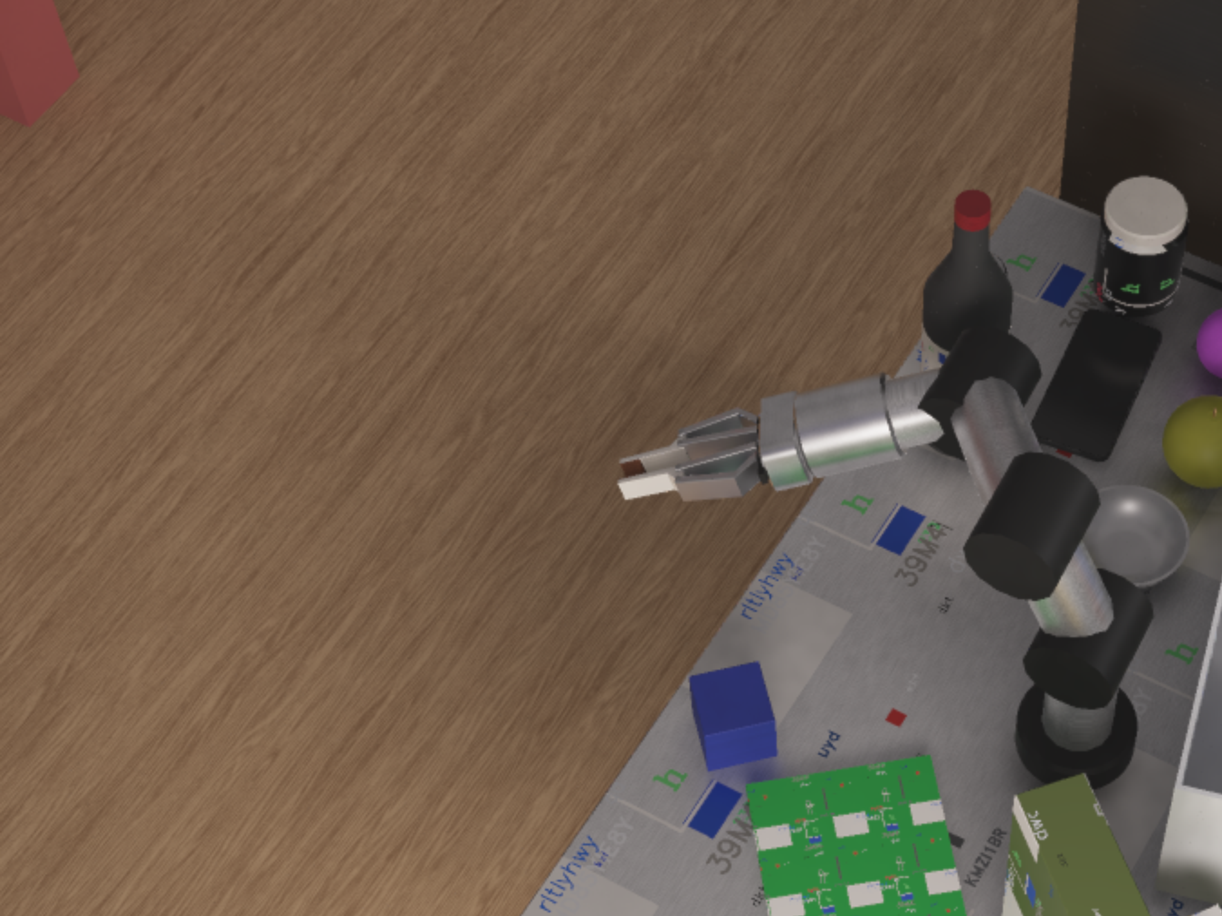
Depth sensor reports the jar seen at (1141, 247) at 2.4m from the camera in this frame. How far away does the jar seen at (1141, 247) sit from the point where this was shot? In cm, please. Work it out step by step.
Depth = 240.0 cm (as stated)
So the depth is 240.0 cm.
